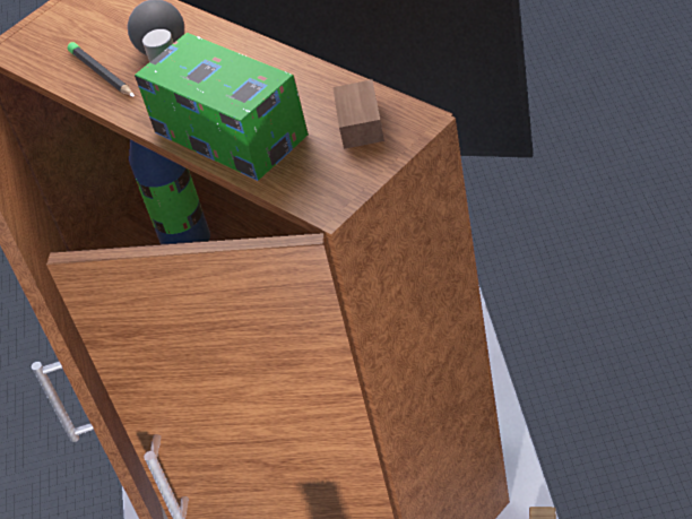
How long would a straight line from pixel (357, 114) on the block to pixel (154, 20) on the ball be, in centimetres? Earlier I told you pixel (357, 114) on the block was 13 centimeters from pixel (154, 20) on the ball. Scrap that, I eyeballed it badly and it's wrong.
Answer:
24.8
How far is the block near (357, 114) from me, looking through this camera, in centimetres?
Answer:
117.7
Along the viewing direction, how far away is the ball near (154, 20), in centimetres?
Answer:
128.8
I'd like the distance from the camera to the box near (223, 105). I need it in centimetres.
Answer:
114.4
